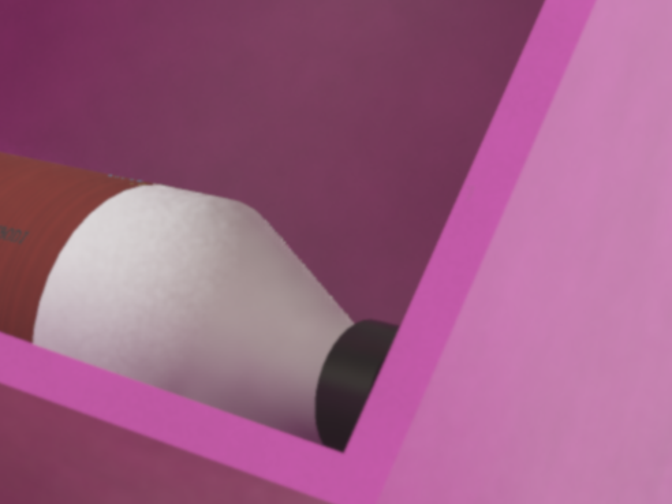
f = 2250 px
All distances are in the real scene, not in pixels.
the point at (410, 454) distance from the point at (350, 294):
25.1cm
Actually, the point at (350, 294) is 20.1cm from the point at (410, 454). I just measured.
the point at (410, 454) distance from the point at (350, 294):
20.1cm
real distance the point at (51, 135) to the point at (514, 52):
10.3cm
